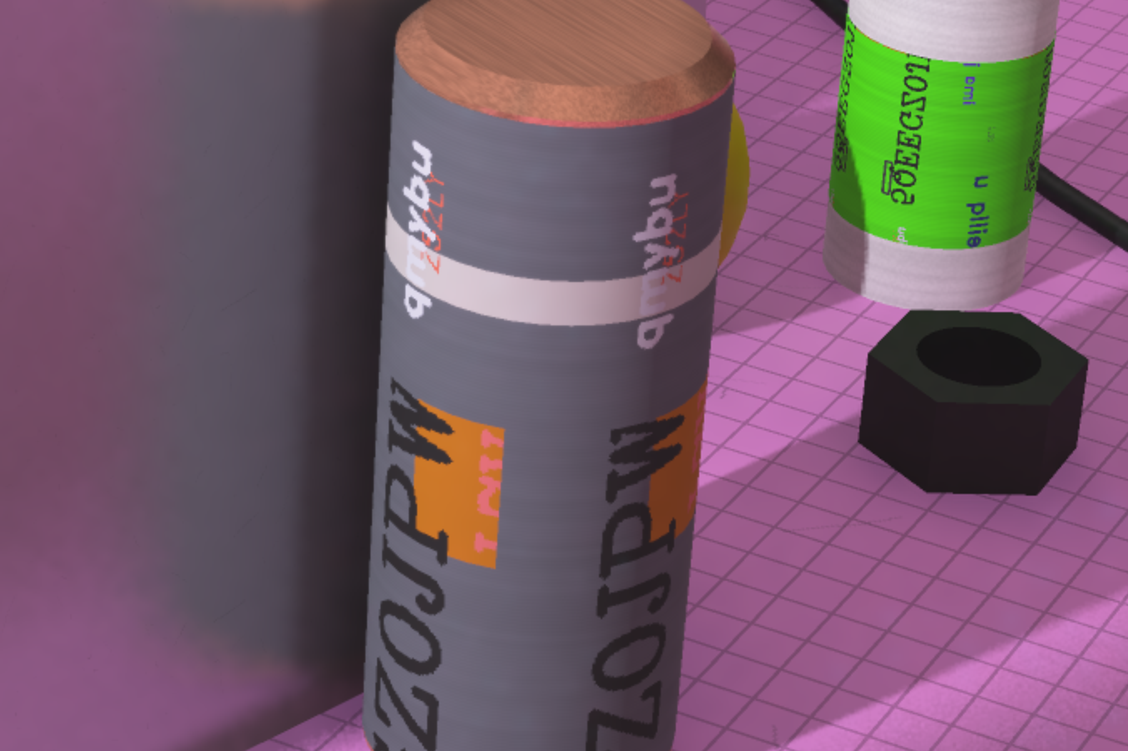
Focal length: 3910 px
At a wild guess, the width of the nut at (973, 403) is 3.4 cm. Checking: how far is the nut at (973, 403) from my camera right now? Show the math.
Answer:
Actual size ~ 4.3 cm
Endpoints: (865, 390), (1080, 414)
Apparent size = sqrt((1080 - 865)**2 + (414 - 390)**2) = 216 px
Distance from the camera = focal length * actual size / apparent size = 3910 * 4.3 / 216 = 77.8 cm
